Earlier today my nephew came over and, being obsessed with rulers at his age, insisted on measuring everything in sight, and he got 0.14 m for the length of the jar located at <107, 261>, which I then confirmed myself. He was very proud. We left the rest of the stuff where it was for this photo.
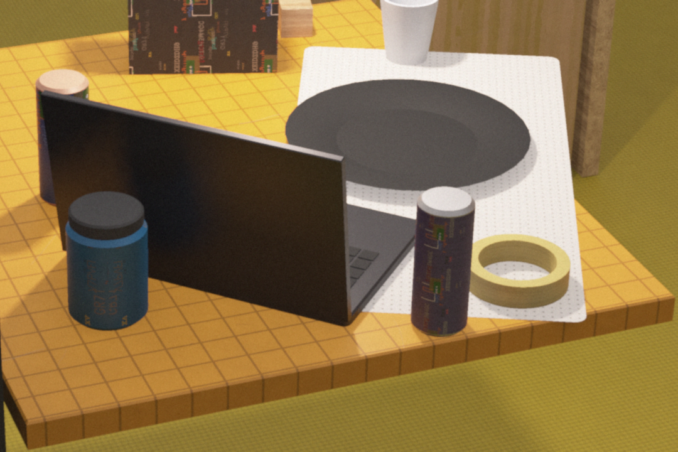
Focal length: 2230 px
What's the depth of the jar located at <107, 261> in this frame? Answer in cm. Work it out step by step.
Physical size ≈ 14.0 cm (from the question)
Edges: (105, 191), (108, 330)
Size in pixels = √((108 − 105)² + (330 − 191)²) = 139 px
Distance = focal length × physical size ÷ size in pixels = 2230 × 14.0 ÷ 139 = 224.6 cm
